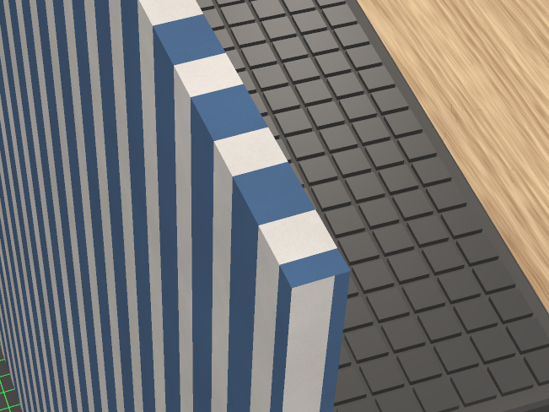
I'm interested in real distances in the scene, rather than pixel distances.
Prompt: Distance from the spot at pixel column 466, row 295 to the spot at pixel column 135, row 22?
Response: Approx. 0.234 metres

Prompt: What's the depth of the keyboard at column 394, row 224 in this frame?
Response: Approx. 0.71 metres

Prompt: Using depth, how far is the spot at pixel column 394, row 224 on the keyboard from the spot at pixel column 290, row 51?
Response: Approx. 0.138 metres

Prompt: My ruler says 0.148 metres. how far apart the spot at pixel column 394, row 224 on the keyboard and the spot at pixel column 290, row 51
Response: 0.148 metres

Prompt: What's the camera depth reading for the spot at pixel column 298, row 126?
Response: Approx. 0.804 metres

